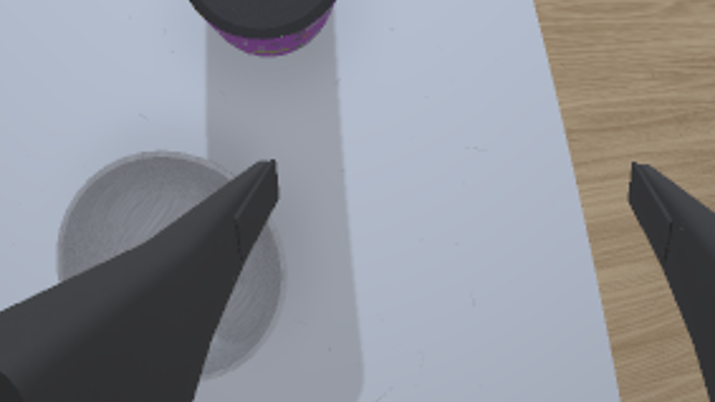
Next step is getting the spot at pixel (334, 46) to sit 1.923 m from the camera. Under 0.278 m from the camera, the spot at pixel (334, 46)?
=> No.
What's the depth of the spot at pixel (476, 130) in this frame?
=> 0.379 m.
